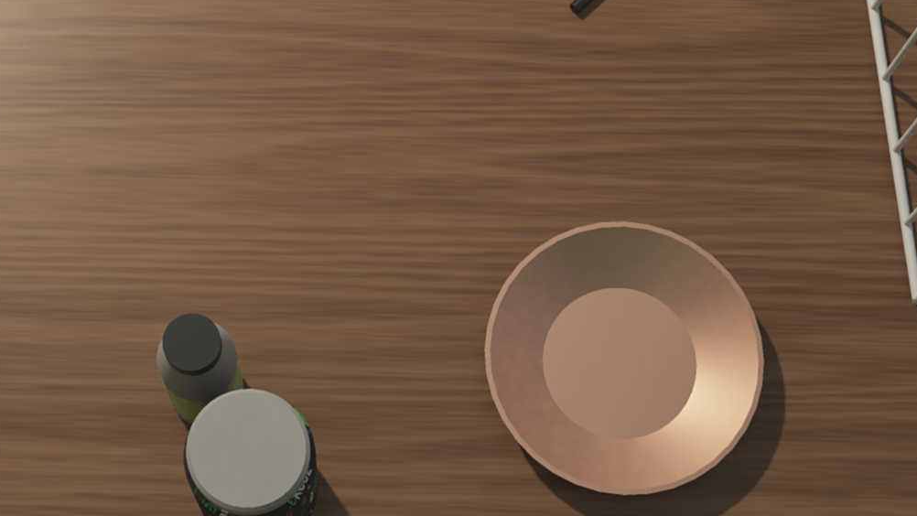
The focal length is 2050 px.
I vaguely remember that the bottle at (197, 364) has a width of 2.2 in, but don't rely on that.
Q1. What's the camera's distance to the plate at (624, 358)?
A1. approx. 45.9 in

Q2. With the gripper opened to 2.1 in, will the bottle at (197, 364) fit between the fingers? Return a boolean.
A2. true

